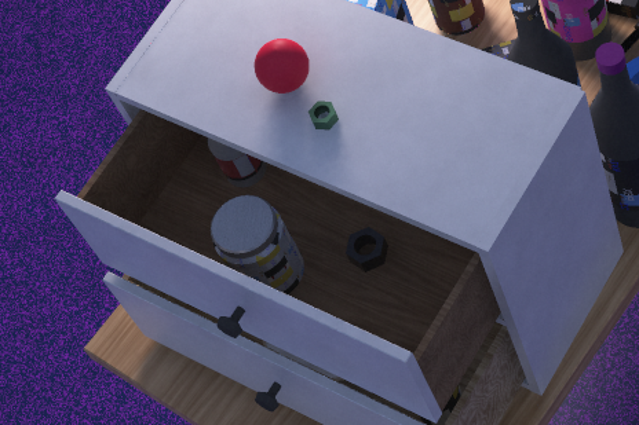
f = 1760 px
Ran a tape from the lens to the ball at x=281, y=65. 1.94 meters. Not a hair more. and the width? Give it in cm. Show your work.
Depth = 194.0 cm (as stated)
Endpoints: (255, 66), (309, 66)
Apparent size = 309 - 255 = 54 px
True size = depth · apparent size / focal length = 194.0 · 54 / 1760 = 6.0 cm
